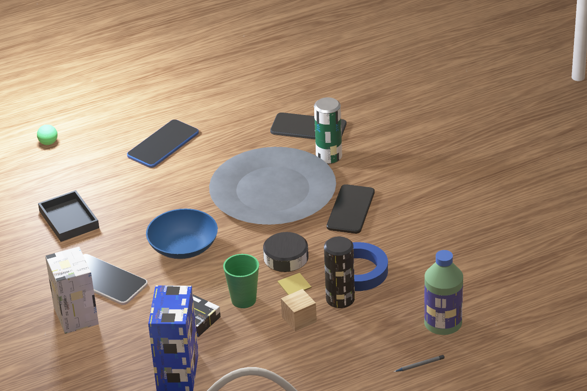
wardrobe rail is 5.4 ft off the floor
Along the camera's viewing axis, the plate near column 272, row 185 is 11.4 ft out.
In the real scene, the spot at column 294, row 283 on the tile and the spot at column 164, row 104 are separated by 2.2 ft, point to point.
